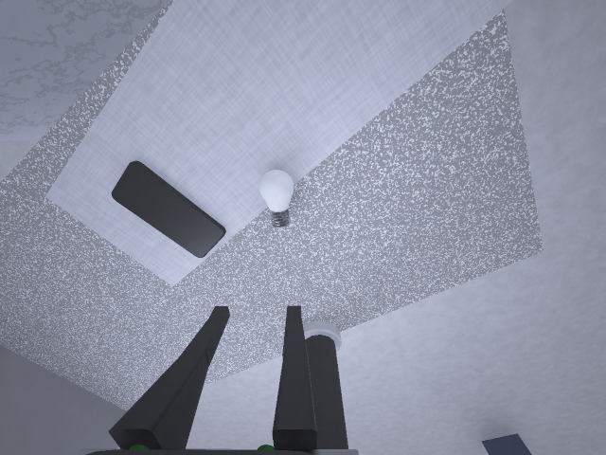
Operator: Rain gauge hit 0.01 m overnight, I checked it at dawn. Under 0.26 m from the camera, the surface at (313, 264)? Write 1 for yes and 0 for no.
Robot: 0
